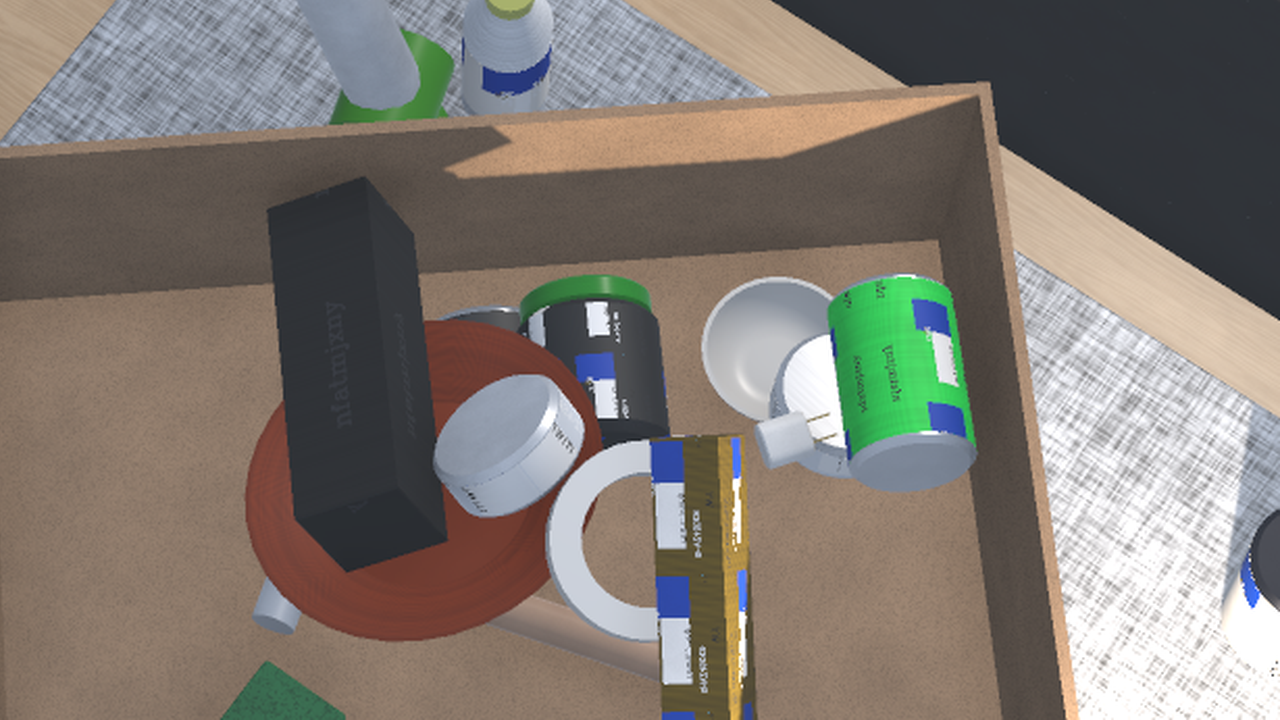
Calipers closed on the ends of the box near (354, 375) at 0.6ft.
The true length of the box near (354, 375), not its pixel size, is 0.6ft.
